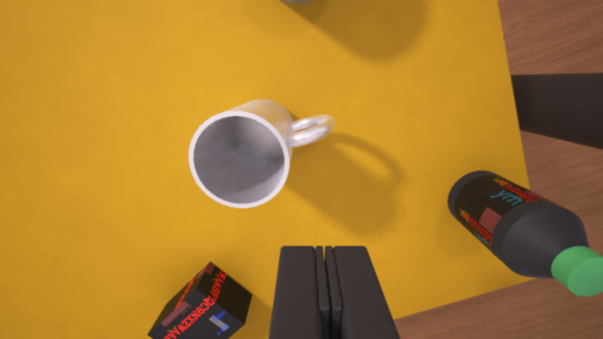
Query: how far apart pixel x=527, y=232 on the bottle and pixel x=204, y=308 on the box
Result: A string stretched from pixel x=527, y=232 on the bottle to pixel x=204, y=308 on the box would measure 30 cm.
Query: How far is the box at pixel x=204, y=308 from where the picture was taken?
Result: Measured from the camera, the box at pixel x=204, y=308 is 30.3 cm away.
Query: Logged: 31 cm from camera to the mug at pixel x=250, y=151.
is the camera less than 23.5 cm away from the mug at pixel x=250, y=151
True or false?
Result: False
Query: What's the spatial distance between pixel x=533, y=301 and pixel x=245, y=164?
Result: Between pixel x=533, y=301 and pixel x=245, y=164, the distance is 179.2 cm.
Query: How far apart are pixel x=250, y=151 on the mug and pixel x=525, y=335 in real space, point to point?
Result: The direct distance between pixel x=250, y=151 on the mug and pixel x=525, y=335 works out to 191.4 cm.
